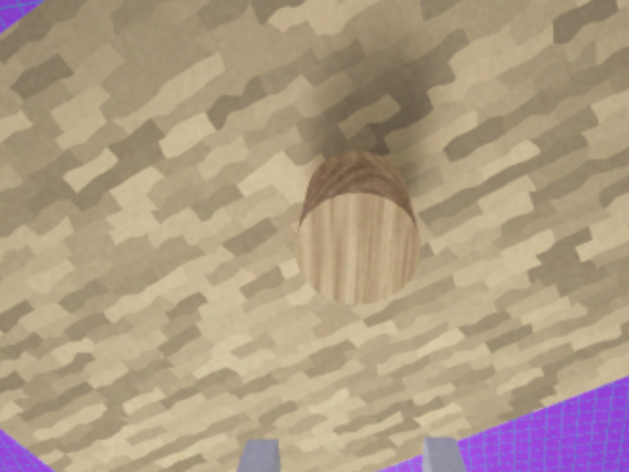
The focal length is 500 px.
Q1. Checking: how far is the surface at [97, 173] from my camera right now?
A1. 30 centimetres

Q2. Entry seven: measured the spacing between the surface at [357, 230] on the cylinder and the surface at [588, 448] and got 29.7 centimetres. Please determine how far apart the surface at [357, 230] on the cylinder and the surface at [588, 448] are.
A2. 29.7 centimetres

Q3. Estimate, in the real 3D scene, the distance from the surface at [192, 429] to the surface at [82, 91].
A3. 25 centimetres

